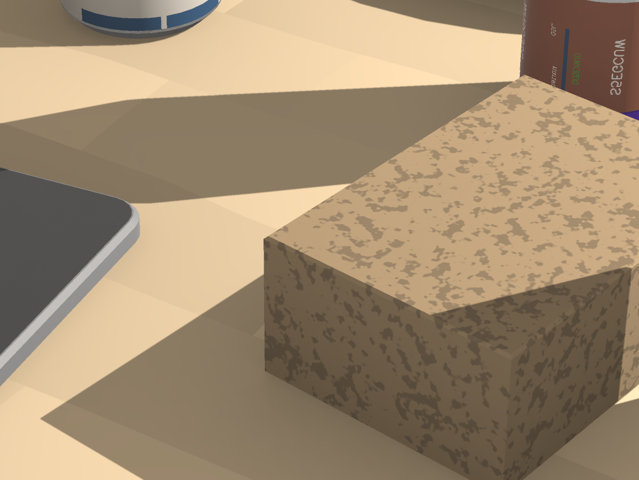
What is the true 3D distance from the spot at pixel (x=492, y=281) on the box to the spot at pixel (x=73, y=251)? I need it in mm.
128 millimeters

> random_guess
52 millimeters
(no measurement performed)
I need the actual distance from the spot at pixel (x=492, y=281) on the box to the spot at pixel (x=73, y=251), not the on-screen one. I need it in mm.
128 millimeters

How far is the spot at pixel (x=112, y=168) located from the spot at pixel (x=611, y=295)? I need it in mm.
178 millimeters

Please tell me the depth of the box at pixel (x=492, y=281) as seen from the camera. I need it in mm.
524 millimeters

